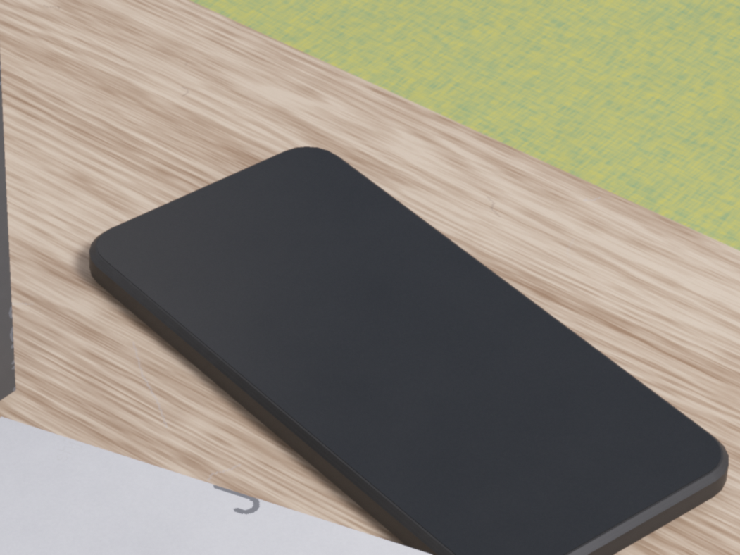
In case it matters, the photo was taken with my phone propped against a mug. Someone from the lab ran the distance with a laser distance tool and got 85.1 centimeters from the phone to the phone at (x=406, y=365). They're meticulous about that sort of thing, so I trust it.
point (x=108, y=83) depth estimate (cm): 97.4
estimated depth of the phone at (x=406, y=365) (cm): 85.1
